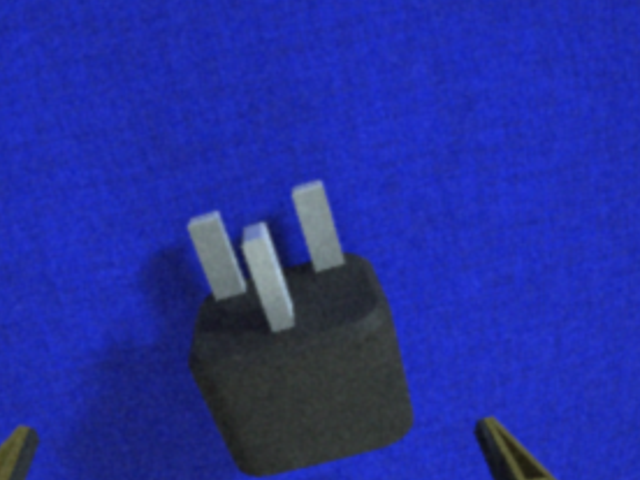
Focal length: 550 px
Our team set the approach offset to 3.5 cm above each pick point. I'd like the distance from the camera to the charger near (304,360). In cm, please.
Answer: 9.5cm
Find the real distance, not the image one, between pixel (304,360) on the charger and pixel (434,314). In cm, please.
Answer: 5cm
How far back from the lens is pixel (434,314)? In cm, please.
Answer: 13.4cm
